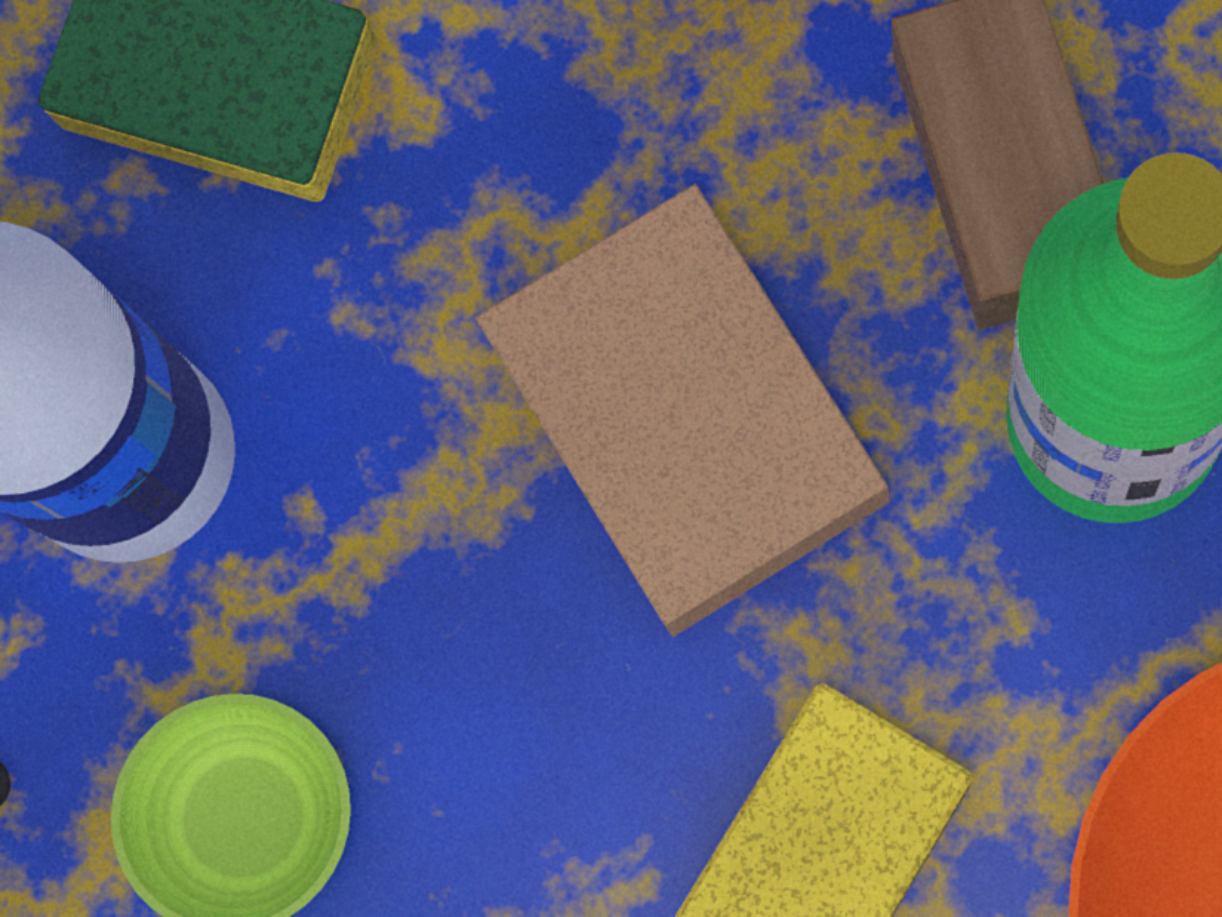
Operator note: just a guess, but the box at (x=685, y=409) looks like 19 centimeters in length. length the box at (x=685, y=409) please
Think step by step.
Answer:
Depth ≈ 113.7 cm
Edges: (587, 250), (783, 566)
Size in the image = √((783 - 587)² + (566 - 250)²) = 372 px
Focal length ≈ 3380 px
Real size = depth × size in the image / focal length = 113.7 × 372 / 3380 = 12.5 cm
